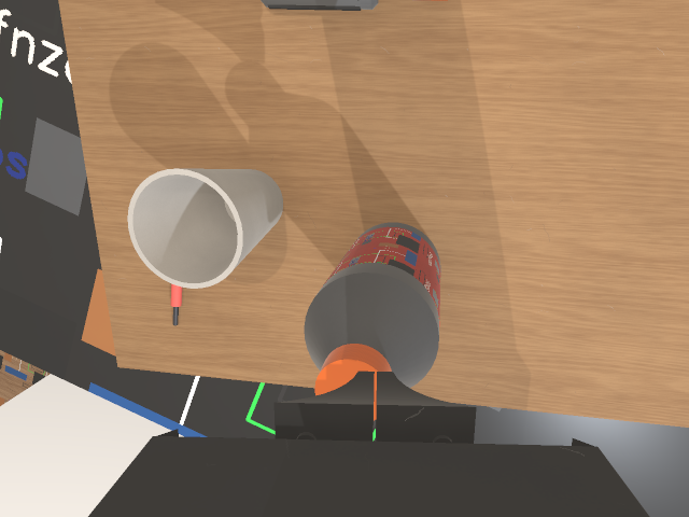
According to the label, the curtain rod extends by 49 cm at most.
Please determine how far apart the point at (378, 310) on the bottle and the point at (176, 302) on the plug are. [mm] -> 222
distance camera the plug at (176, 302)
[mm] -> 369
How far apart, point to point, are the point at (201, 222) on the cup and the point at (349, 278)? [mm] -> 140
